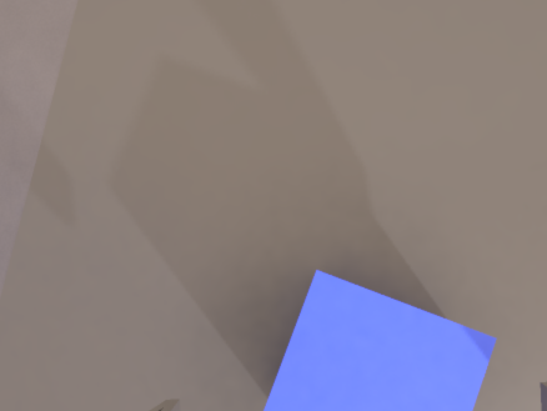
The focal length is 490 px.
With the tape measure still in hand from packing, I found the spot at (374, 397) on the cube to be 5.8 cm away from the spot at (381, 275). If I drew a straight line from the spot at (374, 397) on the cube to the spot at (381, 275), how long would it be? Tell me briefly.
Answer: Straight line: 5.8 cm.
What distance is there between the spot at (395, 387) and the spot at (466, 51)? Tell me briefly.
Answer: 12.6 cm
